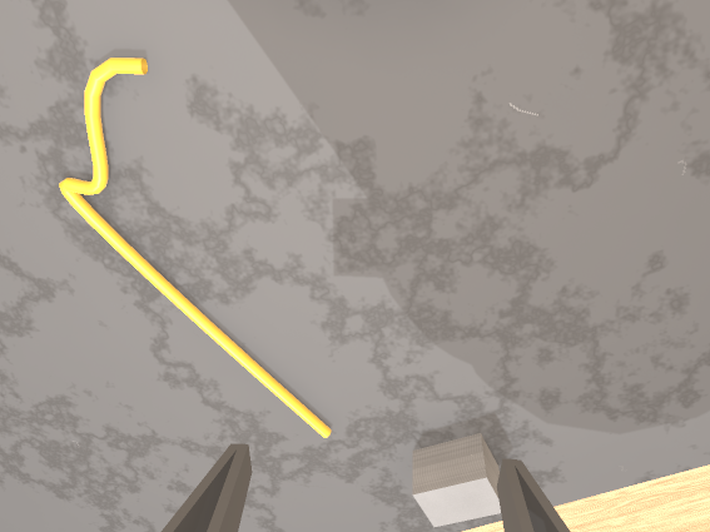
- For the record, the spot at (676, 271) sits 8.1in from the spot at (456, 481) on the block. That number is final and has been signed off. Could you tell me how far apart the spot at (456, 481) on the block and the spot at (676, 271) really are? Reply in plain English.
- Straight-line distance, the spot at (456, 481) on the block to the spot at (676, 271): 8.1in.
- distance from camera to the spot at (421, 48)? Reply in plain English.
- Measured from the camera, the spot at (421, 48) is 11.1in away.
